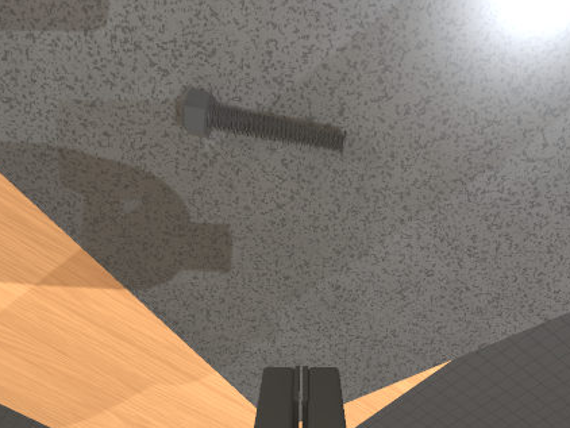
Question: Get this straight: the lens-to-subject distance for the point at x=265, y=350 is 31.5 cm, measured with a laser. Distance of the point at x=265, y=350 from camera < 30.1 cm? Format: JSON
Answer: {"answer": false}

